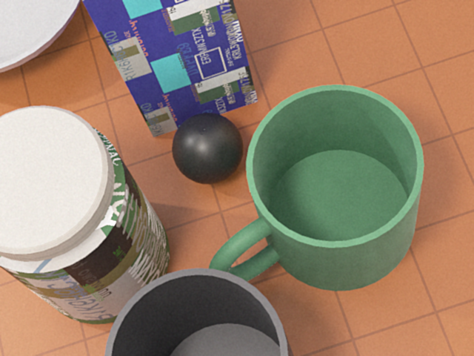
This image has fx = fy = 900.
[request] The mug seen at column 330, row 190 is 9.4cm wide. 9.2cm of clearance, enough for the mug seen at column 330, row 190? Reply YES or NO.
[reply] NO
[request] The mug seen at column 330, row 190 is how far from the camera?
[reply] 52.6cm
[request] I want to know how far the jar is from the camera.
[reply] 40cm
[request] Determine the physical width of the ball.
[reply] 4.1cm
